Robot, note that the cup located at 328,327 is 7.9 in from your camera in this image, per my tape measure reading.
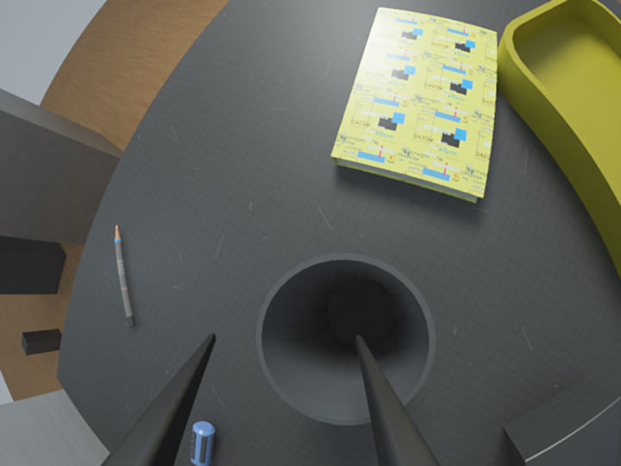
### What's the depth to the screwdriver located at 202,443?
The camera is 8.1 in from the screwdriver located at 202,443.

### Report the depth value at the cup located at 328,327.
7.9 in, going by the figure you gave.

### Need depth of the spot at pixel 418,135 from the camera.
It's 7.5 in away.

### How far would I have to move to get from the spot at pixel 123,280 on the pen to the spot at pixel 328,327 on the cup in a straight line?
I get 8.9 in.

